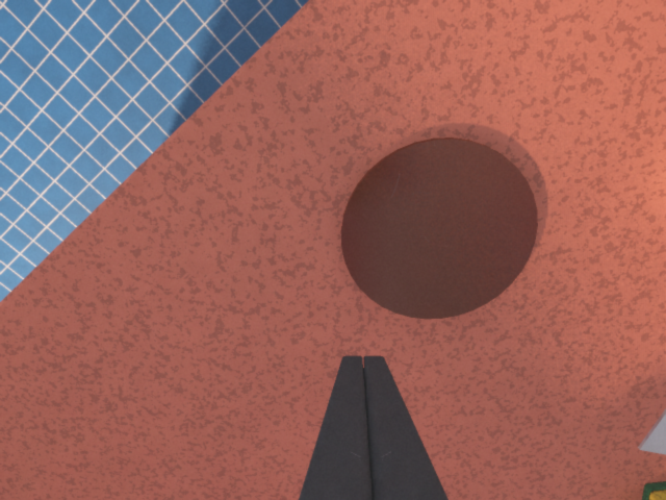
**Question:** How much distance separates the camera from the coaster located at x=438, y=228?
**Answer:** 24.1 centimetres

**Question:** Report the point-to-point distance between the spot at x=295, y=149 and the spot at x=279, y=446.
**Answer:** 20.7 centimetres

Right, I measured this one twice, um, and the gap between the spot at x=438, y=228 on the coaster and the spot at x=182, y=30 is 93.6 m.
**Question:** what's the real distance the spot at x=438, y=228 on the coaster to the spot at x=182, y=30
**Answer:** That 93.6 m doesn't fit this picture. I'd estimate 93.6 centimetres.

